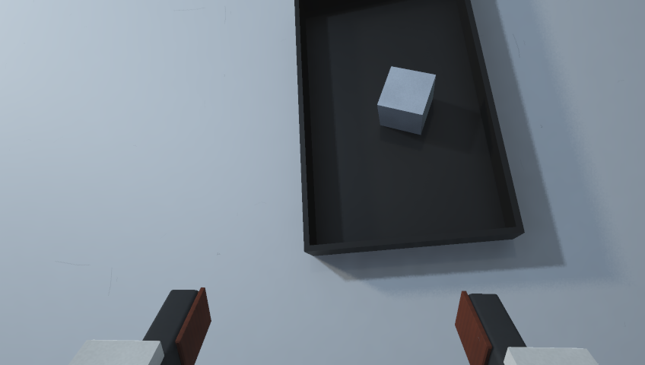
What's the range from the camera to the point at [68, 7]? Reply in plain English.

38.9cm or so.

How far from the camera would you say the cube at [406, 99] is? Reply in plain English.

The depth is 23.5cm.

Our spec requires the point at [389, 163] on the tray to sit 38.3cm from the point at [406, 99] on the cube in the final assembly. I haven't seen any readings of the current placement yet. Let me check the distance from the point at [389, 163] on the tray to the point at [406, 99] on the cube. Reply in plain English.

Close to 4.6cm.

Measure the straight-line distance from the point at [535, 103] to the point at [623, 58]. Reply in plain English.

They're about 6.5cm apart.

